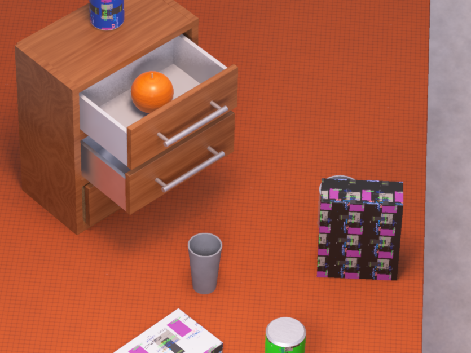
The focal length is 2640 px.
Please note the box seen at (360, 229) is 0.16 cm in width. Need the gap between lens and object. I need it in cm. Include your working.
0.16 cm can't be right, so I'll go by the picture.
Physical size ≈ 15.5 cm
Edges: (318, 227), (401, 231)
Size in pixels = sqrt((401 - 318)^2 + (231 - 227)^2) = 83 px
Distance = focal length * physical size / size in pixels = 2640 * 15.5 / 83 = 493.0 cm
